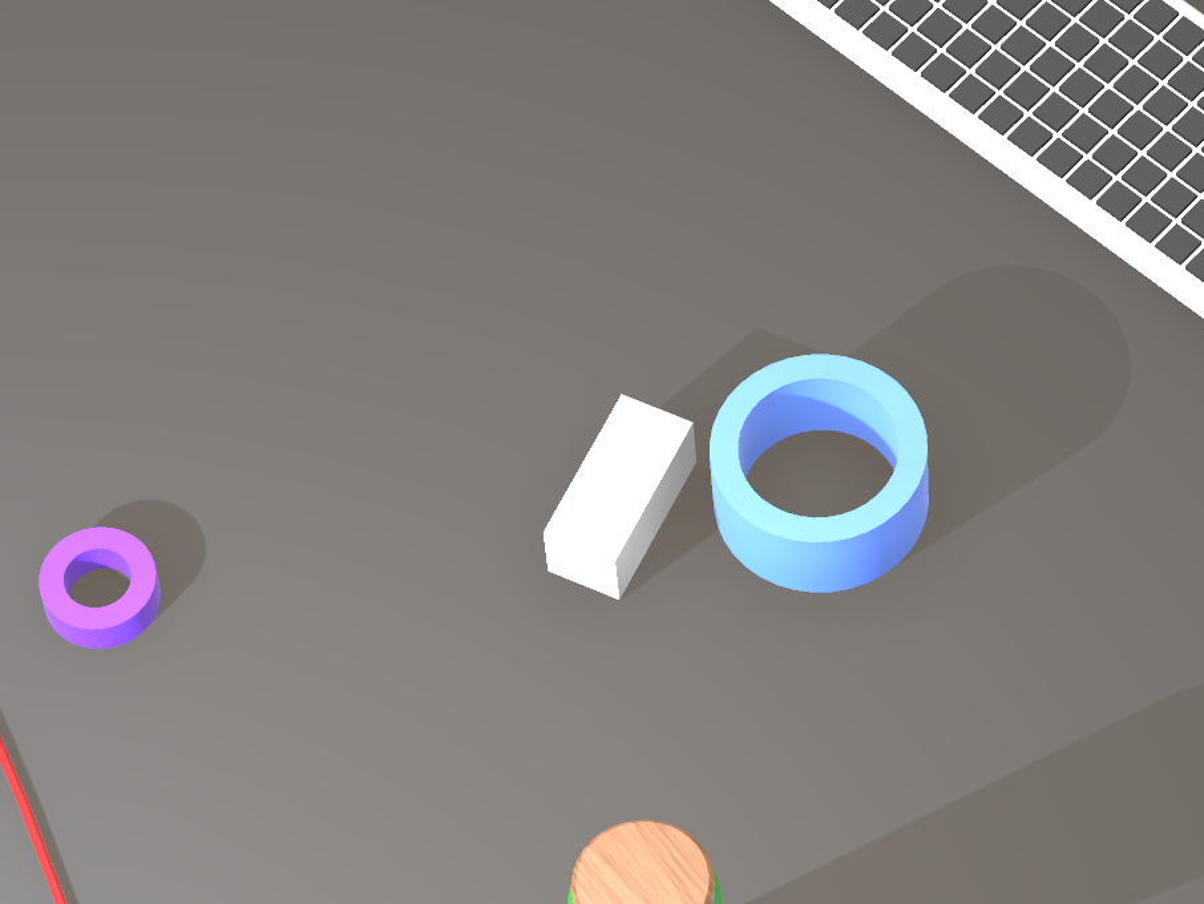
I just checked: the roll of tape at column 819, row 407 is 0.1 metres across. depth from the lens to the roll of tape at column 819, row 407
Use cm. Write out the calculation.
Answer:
True size ≈ 10.0 cm (given)
Edges: (712, 476), (927, 470)
Size in the image = √((927 - 712)² + (476 - 470)²) = 215 px
Focal length ≈ 6400 px
Distance from the camera = focal length × true size / size in the image = 6400 × 10.0 / 215 = 297.7 cm
